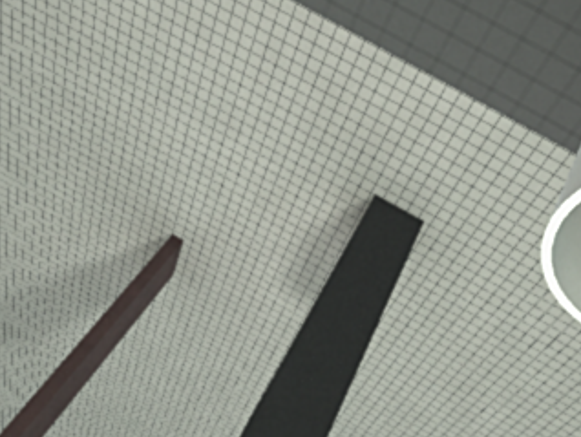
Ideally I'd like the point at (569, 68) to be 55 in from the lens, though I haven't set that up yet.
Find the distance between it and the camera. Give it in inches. 12 in
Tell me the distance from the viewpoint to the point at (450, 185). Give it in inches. 59 in
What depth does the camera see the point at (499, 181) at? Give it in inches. 57 in
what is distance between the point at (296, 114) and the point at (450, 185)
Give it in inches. 14 in
